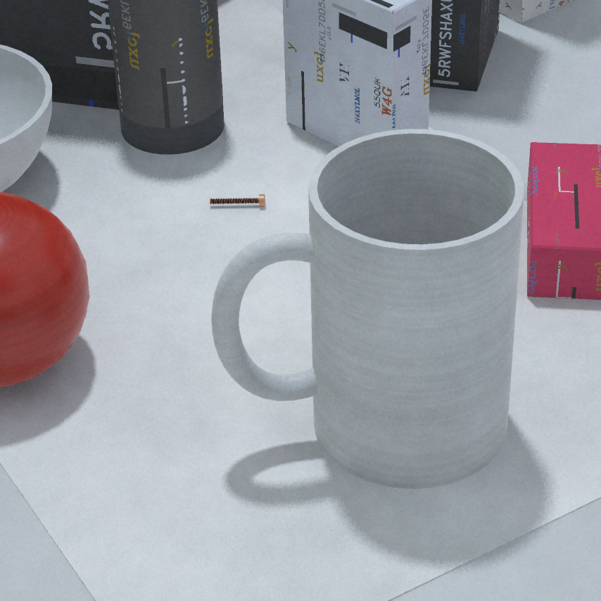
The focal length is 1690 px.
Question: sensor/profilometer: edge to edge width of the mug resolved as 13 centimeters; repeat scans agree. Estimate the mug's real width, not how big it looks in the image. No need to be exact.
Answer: 13 centimeters, going by the figure you gave.

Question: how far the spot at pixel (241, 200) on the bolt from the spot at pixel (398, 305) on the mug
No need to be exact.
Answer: I get 26 centimeters.

